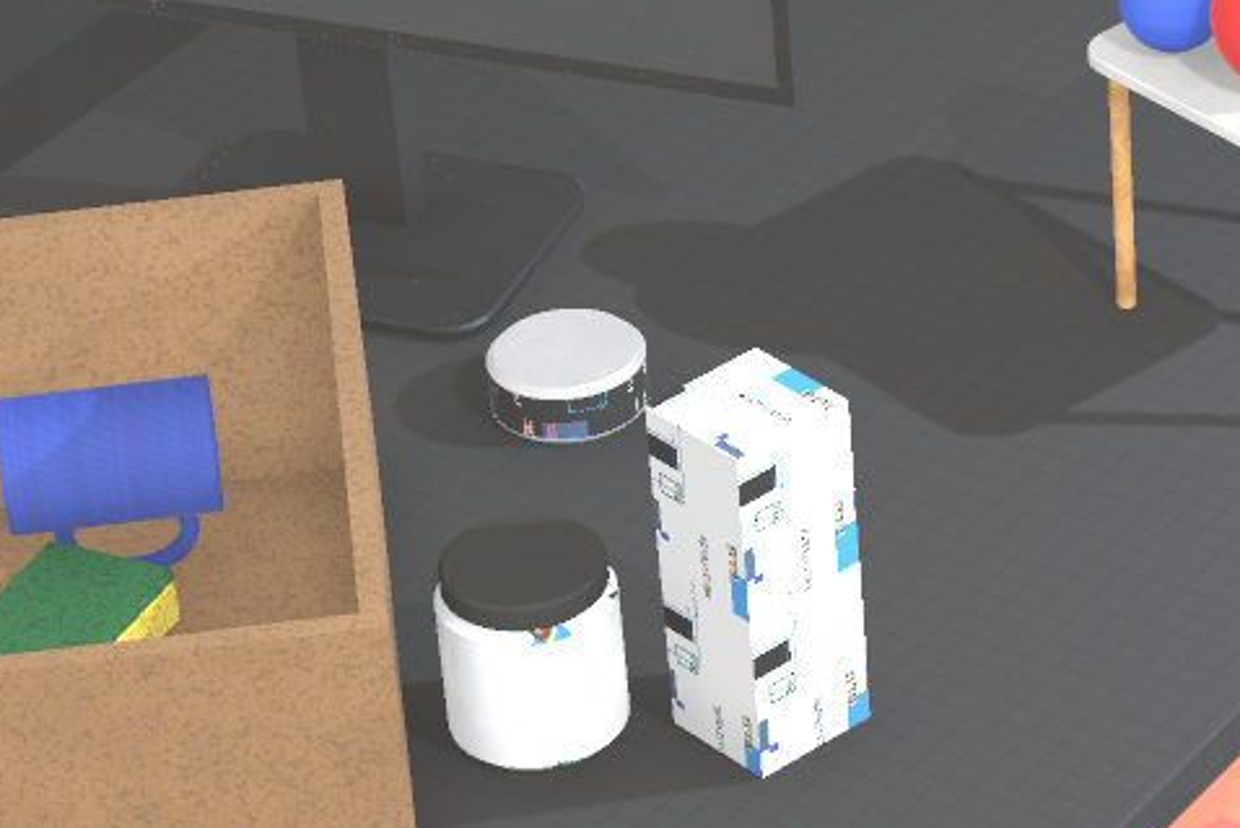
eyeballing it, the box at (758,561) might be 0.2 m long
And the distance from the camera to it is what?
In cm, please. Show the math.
Physical span ≈ 20.2 cm
Edge pixels: (741, 358), (779, 766)
Span in pixels = √((779 - 741)² + (766 - 358)²) = 410 px
Focal length ≈ 6070 px
Distance = focal length · physical span / span in pixels = 6070 · 20.2 / 410 = 299.1 cm
